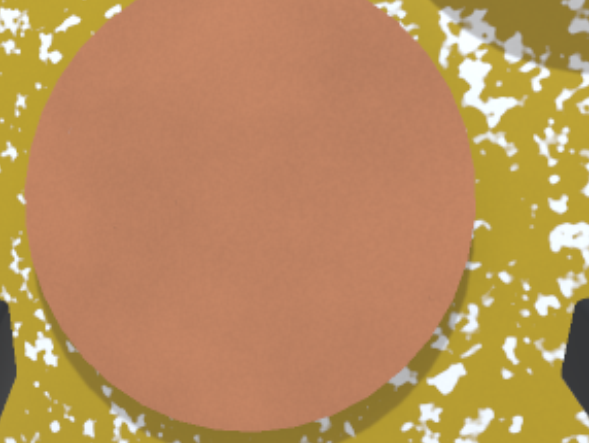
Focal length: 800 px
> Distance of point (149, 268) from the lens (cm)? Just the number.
15
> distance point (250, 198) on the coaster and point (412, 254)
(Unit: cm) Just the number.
3
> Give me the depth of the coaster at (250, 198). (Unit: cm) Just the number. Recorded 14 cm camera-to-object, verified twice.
14
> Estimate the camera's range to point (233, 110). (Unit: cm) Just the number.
14
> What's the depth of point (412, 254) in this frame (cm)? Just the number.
14
